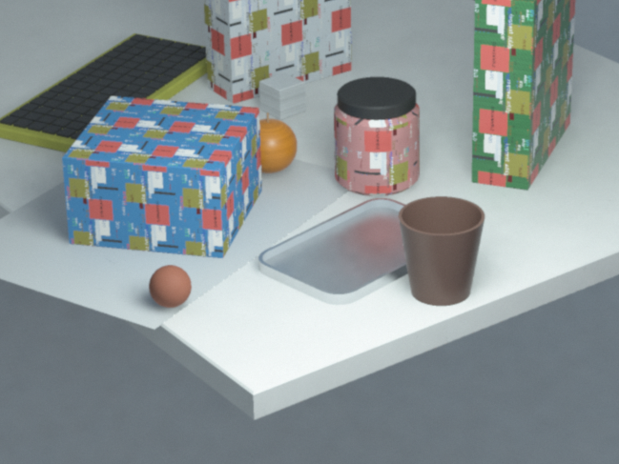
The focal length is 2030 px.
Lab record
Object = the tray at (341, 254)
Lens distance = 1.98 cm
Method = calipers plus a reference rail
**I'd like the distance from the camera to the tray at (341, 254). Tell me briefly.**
About 1.98 m, going by the photo. Is 1.98 cm a typo?

